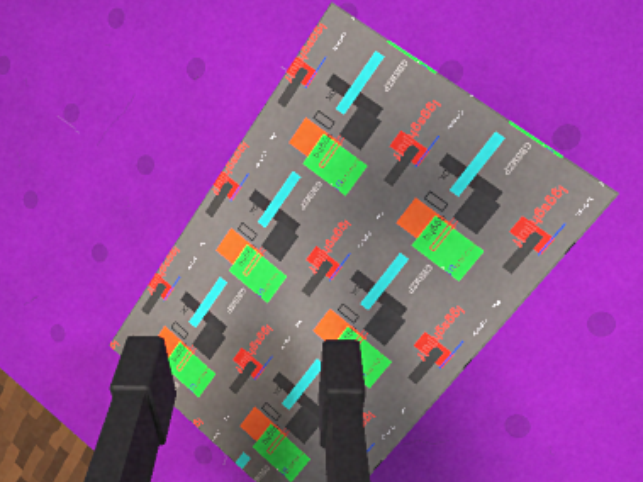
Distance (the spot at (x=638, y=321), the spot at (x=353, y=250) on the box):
123 millimeters
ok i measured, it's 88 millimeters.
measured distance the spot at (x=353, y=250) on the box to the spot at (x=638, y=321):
88 millimeters
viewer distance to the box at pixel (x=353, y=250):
137 millimeters
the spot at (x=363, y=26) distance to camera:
139 millimeters
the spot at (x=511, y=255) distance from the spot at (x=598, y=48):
73 millimeters
